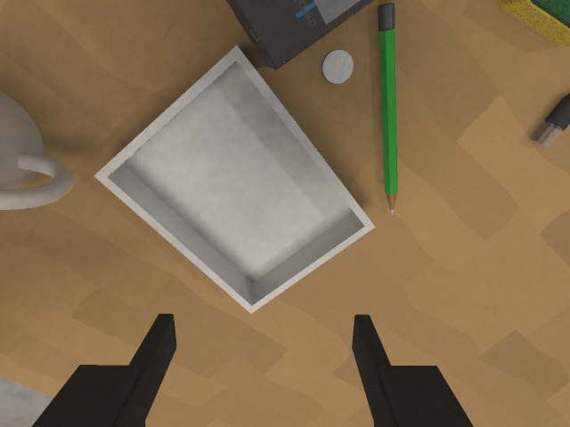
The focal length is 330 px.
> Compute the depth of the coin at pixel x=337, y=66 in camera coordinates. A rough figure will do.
21 centimetres
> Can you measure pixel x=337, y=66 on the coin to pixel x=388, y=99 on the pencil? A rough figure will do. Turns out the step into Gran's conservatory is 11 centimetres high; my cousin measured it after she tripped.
4 centimetres
